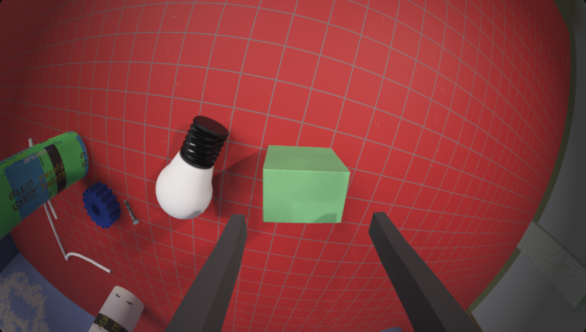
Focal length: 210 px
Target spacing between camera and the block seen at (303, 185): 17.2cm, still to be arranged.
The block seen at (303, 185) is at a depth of 10.9cm.
